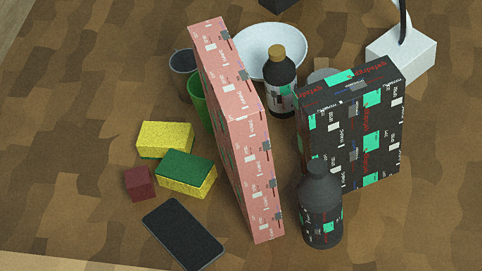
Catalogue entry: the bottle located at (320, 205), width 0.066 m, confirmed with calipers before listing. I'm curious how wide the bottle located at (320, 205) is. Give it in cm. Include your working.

Real span ≈ 6.6 cm, as given
There's nothing to calculate: the width is 6.6 cm.
